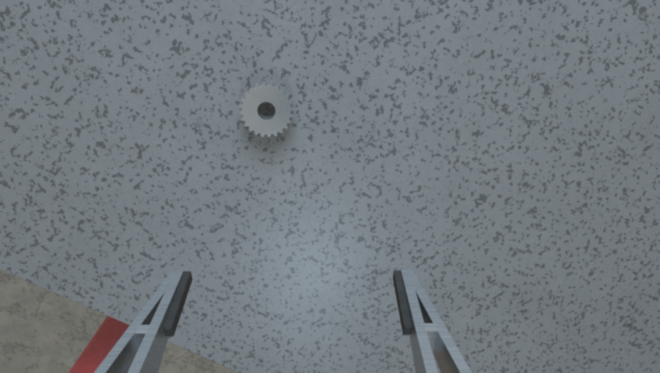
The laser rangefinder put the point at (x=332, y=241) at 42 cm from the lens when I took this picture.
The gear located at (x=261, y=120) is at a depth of 36.6 cm.
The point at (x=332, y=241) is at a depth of 42 cm.
